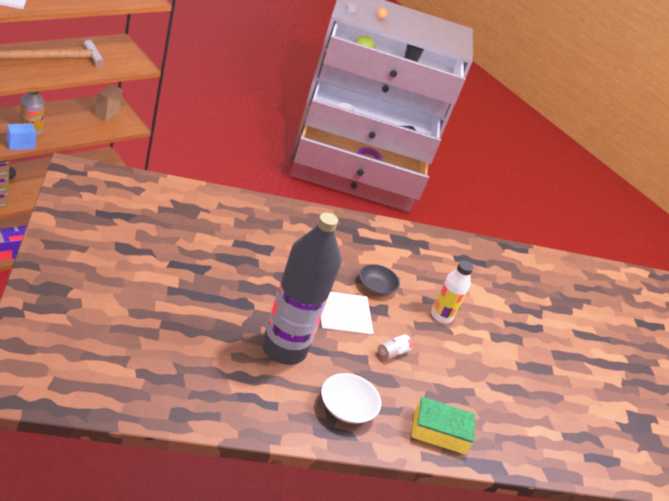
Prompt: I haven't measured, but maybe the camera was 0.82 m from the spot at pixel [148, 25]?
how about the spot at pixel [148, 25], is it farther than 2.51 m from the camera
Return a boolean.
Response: true

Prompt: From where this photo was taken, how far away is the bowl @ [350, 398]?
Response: 1.56 m

